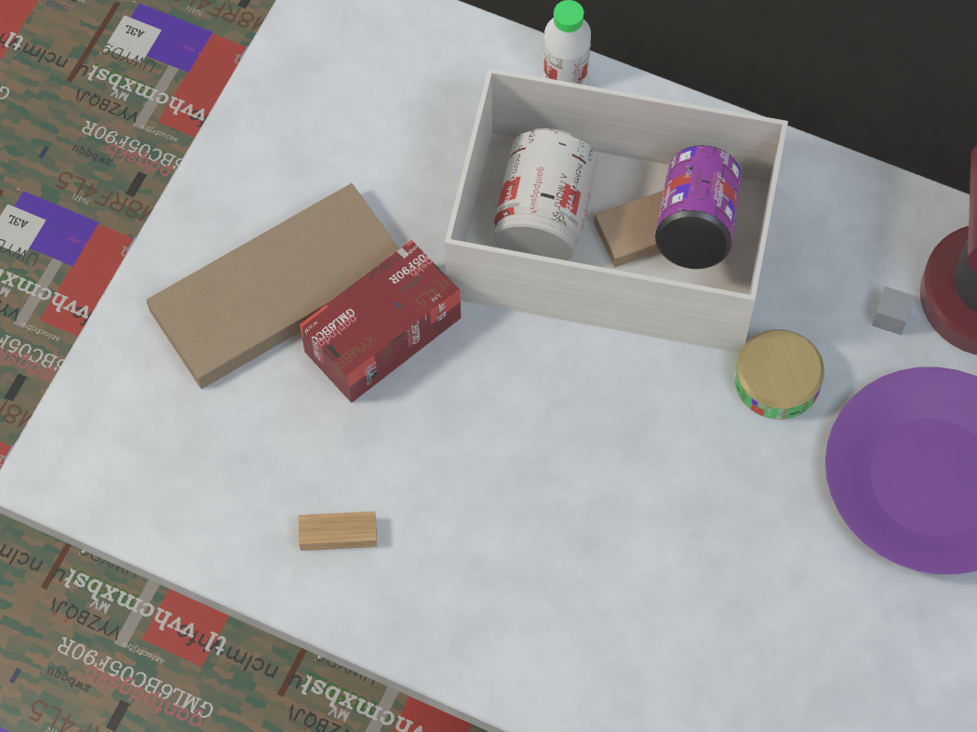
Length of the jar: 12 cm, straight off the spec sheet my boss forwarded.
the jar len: 12 cm
